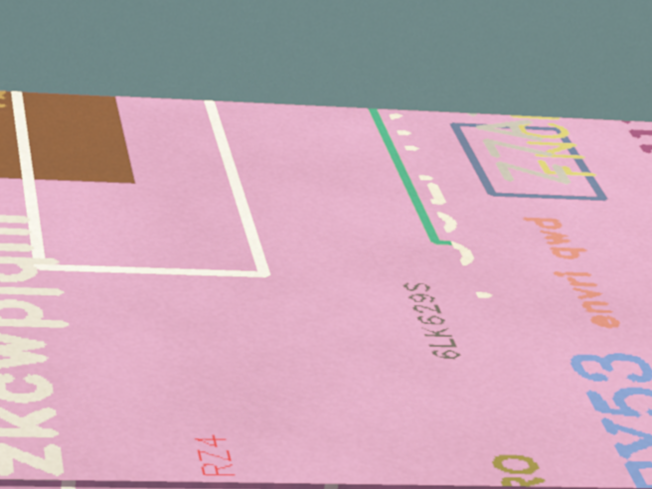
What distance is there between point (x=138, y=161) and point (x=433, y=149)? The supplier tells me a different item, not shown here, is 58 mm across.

approx. 50 mm

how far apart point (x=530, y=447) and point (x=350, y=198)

approx. 73 mm

